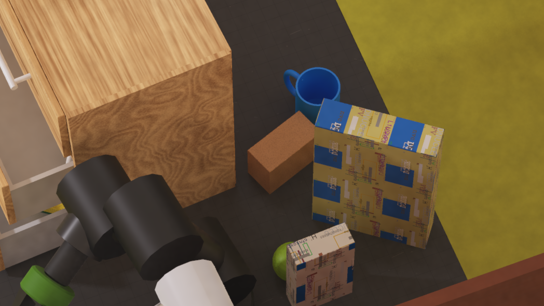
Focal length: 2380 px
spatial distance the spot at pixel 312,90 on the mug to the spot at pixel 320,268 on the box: 0.39 meters
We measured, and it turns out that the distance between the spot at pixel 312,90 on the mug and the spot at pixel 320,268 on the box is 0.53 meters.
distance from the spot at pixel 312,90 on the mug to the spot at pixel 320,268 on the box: 0.53 meters
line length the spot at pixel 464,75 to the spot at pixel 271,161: 1.68 meters
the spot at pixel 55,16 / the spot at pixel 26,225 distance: 0.5 meters
